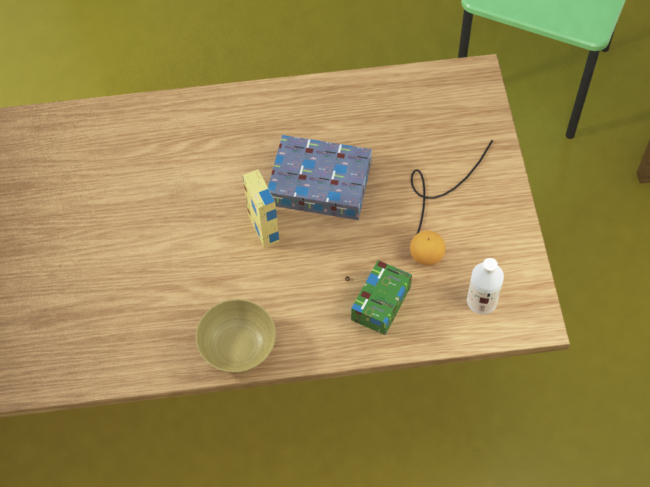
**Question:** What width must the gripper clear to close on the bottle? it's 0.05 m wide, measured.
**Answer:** 0.05 m

